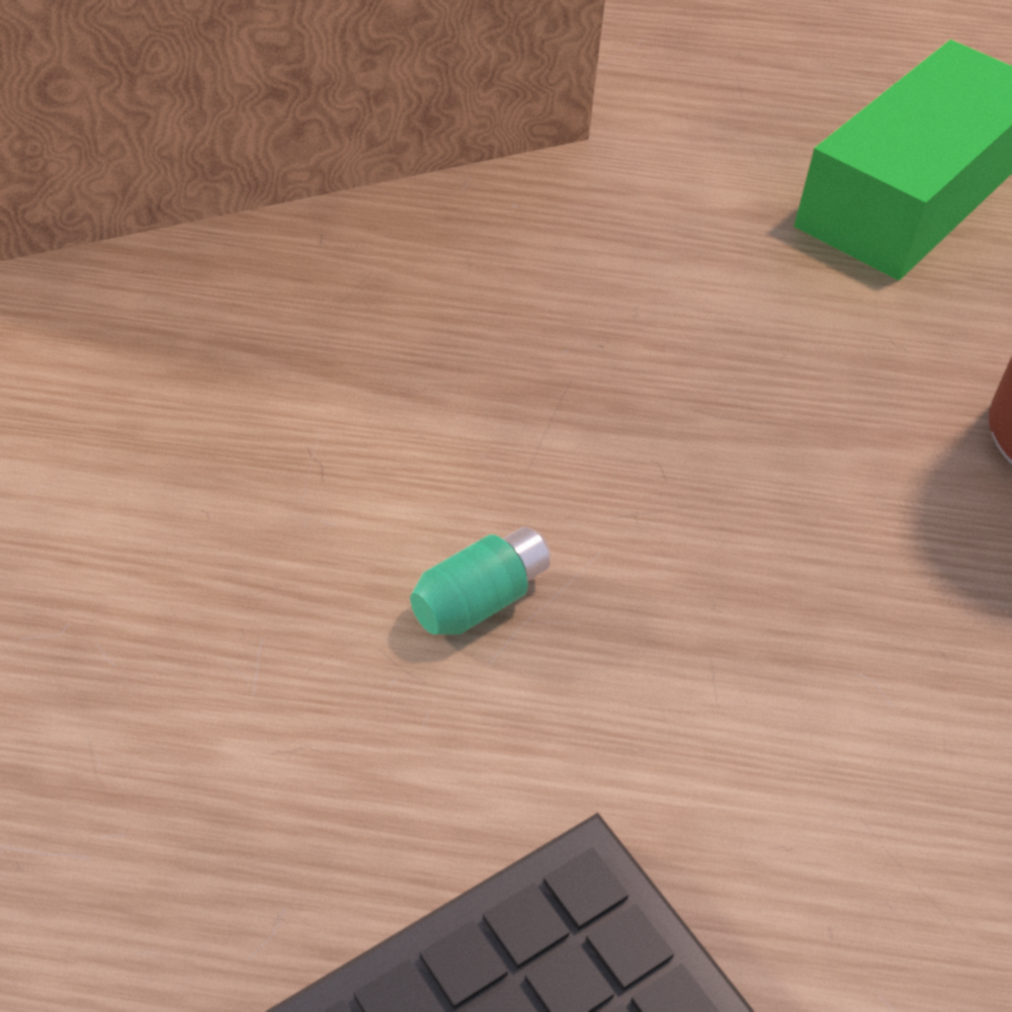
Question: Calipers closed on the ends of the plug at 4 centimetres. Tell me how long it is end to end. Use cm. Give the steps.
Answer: Real size = 4.0 cm (from the question)
So the length is 4.0 cm.
